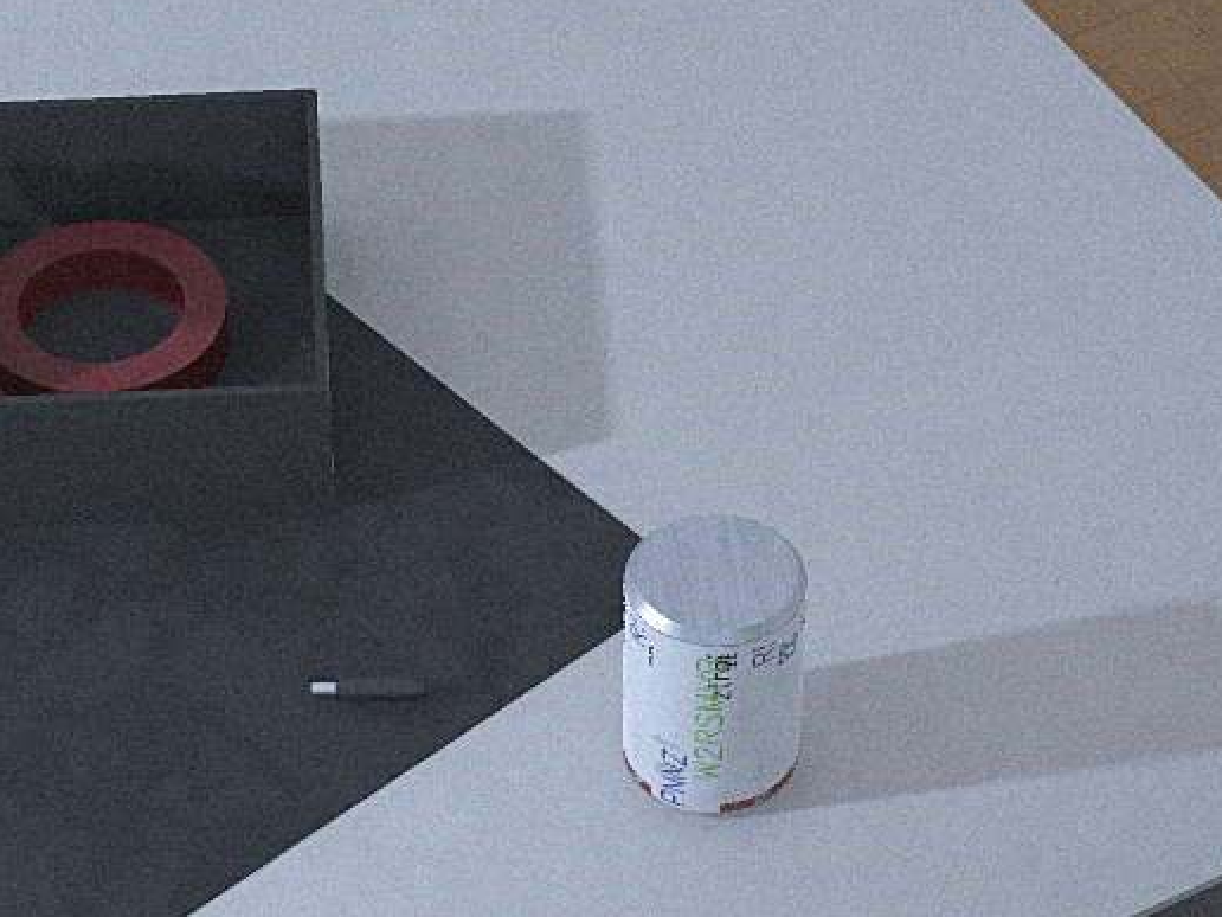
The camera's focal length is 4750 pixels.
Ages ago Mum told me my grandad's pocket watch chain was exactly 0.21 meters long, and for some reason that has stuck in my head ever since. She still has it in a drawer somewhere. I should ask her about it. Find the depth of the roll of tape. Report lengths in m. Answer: approx. 2.18 meters
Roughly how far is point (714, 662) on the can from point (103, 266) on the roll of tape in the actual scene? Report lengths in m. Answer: approx. 0.43 meters
